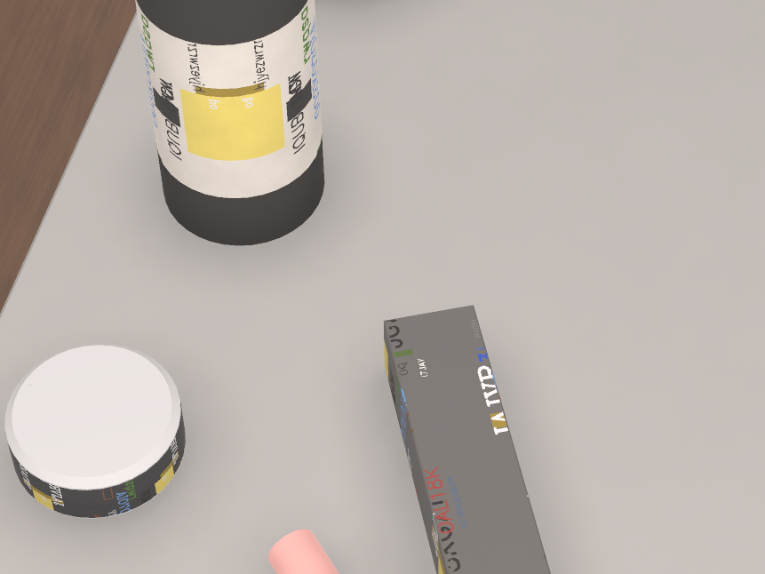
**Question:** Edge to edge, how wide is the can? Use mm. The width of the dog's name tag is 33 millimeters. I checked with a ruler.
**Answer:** About 83 millimeters.

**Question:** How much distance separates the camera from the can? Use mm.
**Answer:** About 1060 millimeters.

